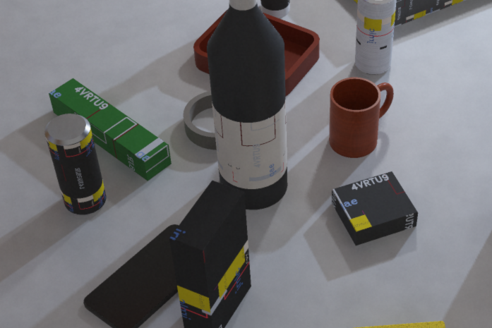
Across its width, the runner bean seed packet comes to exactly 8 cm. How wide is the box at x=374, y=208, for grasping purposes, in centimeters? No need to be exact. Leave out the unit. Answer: 9
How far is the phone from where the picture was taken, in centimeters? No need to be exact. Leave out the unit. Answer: 120
